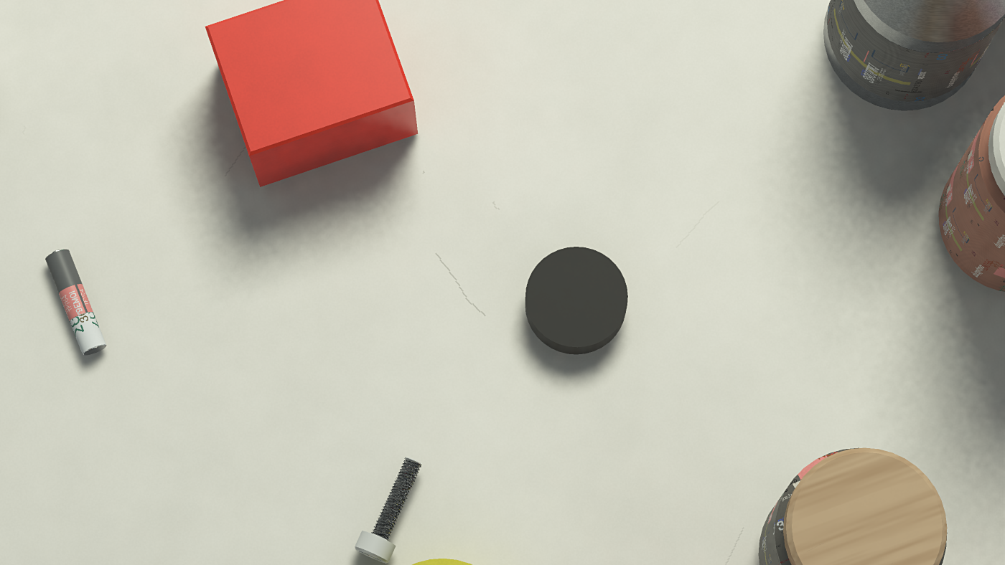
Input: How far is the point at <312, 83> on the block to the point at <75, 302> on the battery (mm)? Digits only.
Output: 136
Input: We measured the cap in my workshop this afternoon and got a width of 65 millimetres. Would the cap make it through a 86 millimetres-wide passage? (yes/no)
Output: Yes.
